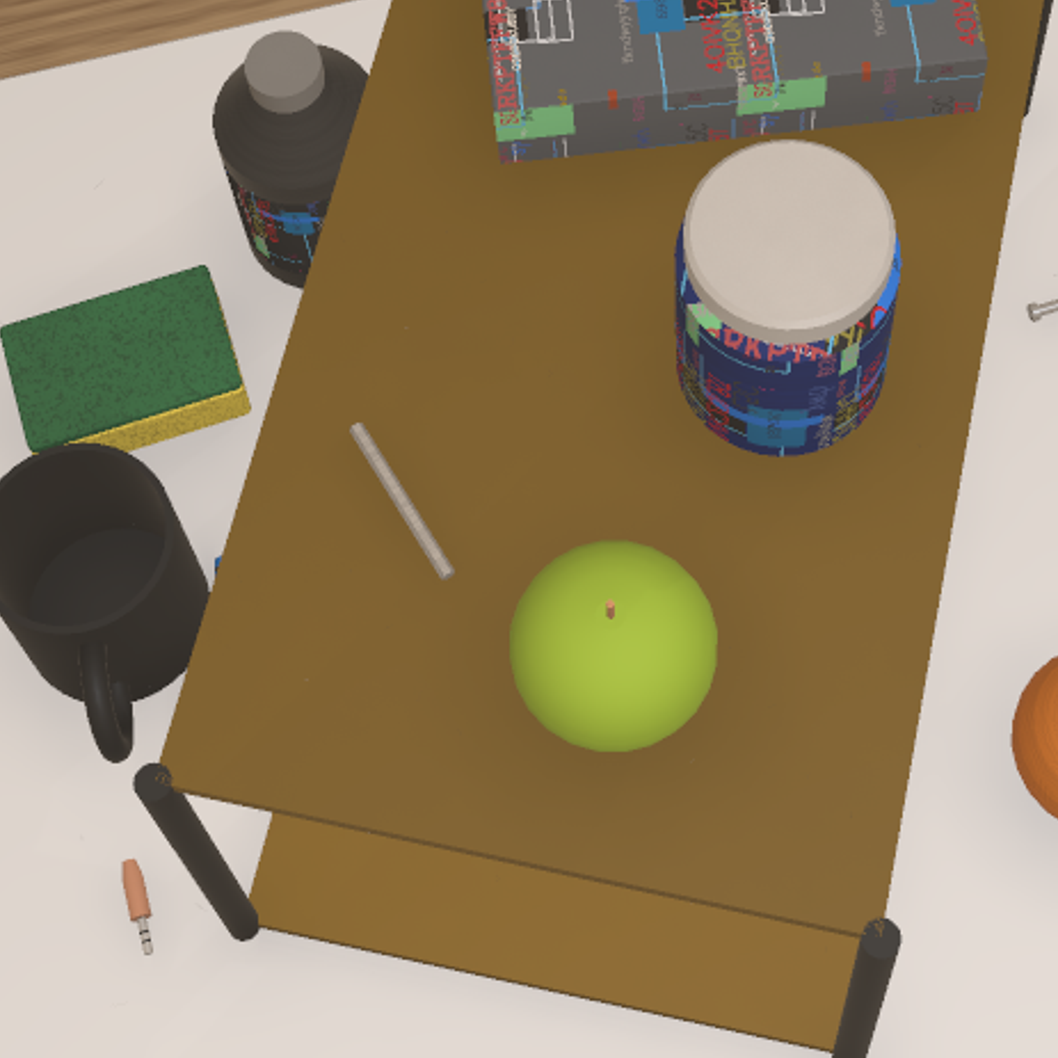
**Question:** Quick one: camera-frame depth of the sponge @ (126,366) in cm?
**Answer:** Along the camera's viewing axis, the sponge @ (126,366) is 112.3 cm out.

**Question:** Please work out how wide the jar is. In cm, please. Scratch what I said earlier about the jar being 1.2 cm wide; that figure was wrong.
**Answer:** The true width of the jar is 6.8 cm.

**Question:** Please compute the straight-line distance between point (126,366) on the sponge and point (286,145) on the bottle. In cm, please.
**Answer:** Point (126,366) on the sponge and point (286,145) on the bottle are 12.2 cm apart.

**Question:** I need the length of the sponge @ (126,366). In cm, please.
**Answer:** The span of the sponge @ (126,366) along its longest direction is 8.9 cm.

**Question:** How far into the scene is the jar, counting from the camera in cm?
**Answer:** The jar is at a depth of 83.5 cm.

